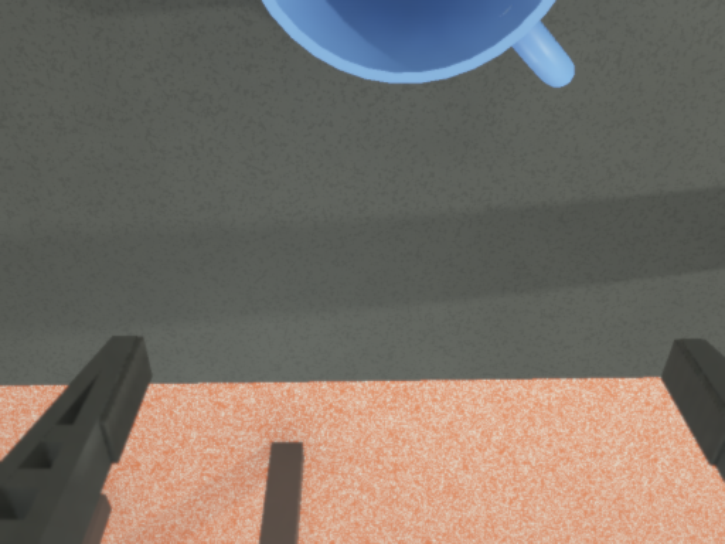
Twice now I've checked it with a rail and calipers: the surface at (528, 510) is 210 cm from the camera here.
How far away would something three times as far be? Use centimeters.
That comes to 630 cm.
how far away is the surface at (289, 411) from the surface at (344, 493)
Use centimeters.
It comes to 41.9 cm.
